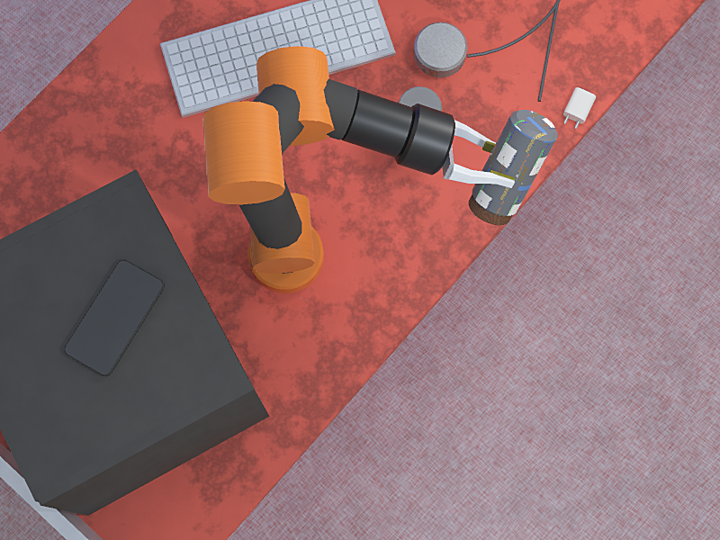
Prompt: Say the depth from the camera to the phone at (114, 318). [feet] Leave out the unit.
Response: 5.3

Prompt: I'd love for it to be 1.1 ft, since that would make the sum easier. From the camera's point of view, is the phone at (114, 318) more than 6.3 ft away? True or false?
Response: False

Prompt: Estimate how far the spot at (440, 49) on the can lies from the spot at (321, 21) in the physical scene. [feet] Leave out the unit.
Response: 0.7

